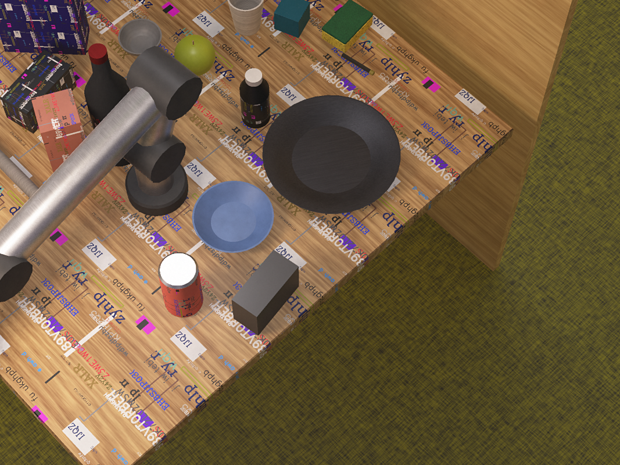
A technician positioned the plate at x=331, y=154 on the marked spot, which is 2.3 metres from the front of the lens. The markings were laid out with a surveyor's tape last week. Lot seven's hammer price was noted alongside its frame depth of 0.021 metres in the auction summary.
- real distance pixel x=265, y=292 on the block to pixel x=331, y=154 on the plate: 0.3 metres.
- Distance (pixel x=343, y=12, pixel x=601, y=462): 1.1 metres.
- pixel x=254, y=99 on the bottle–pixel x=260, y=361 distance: 0.8 metres.
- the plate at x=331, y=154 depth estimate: 2.3 metres.
